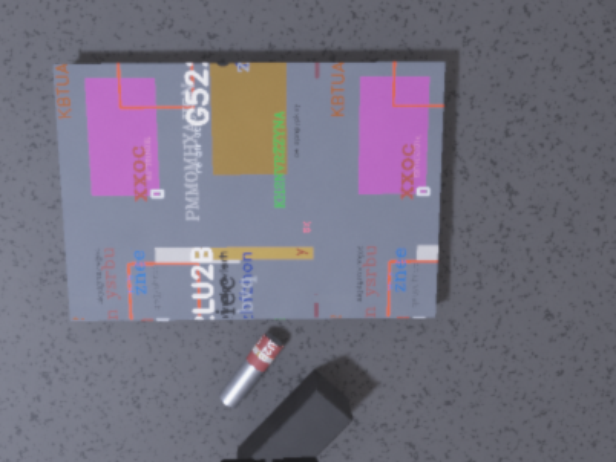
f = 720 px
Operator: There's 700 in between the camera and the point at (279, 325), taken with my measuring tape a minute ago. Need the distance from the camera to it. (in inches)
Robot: I think there's been a mix-up: it looks like 17.8 in, not 700 in.
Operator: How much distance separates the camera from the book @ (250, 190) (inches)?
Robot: Close to 16.4 in.
